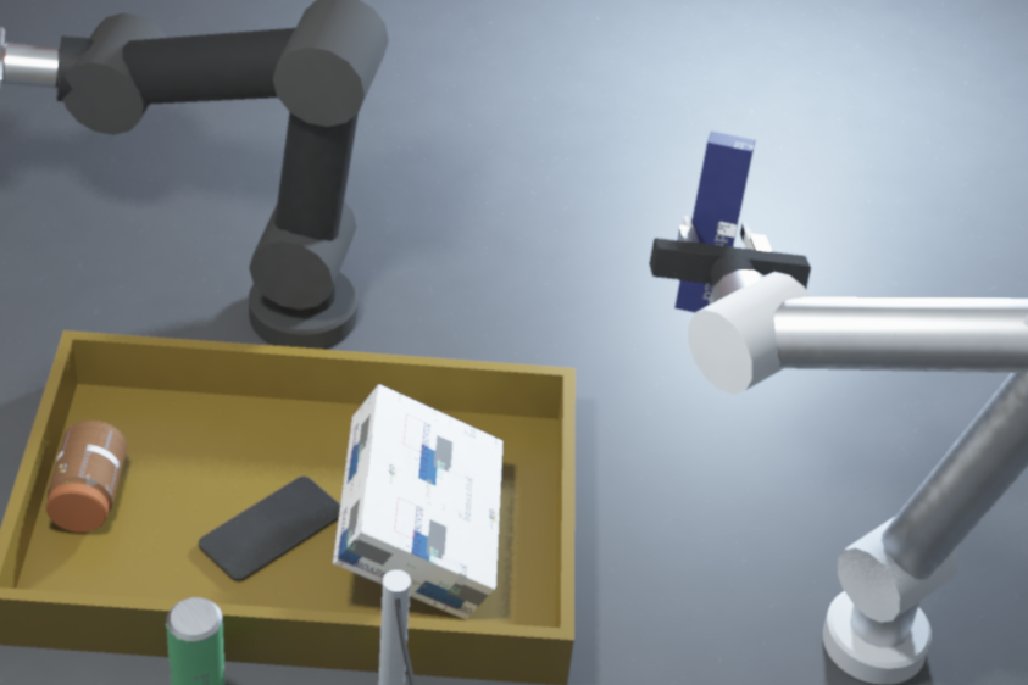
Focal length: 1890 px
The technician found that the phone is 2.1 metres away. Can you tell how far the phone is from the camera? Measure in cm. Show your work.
Distance: about 210.0 cm, as given
There's nothing to calculate: the depth is 210.0 cm.
